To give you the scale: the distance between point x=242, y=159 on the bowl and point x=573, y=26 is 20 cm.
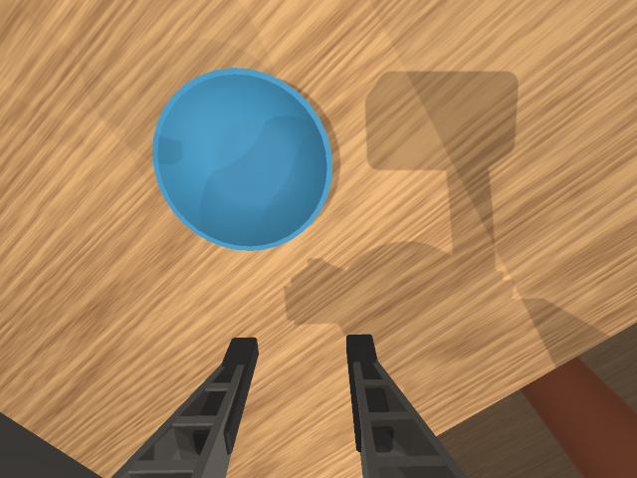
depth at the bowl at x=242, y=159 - 21 cm
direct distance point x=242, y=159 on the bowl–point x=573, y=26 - 20 cm
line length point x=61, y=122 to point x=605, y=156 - 34 cm
